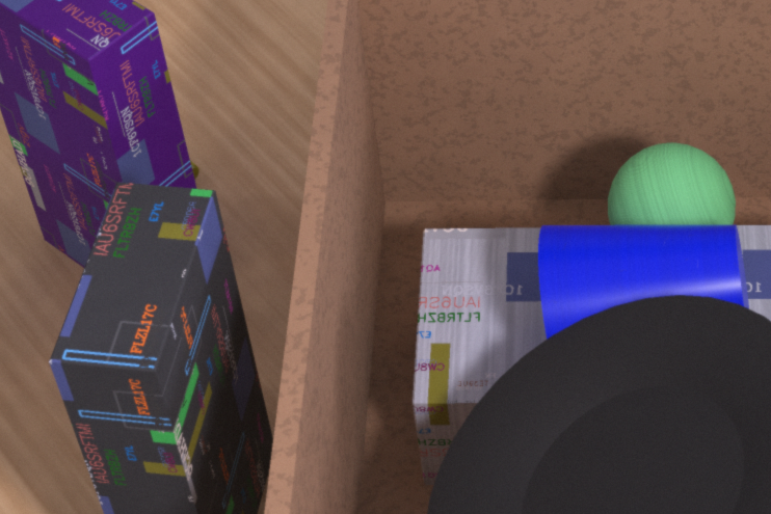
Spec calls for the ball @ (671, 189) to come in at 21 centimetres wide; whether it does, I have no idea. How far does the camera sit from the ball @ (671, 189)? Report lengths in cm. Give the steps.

Actual span: about 5.2 cm
Edges: (612, 183), (730, 183)
Span in the image = 730 - 612 = 118 px
Focal length: about 1970 px
Distance = focal length * actual span / span in the image = 1970 * 5.2 / 118 = 86.8 cm
